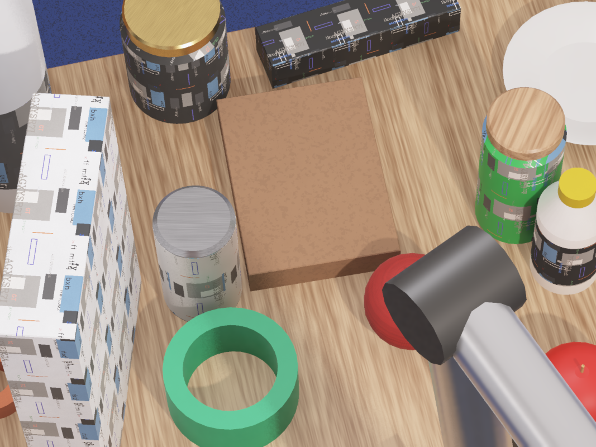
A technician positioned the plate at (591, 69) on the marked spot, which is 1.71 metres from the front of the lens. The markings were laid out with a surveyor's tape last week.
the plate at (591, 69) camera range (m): 1.71
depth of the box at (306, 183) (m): 1.64
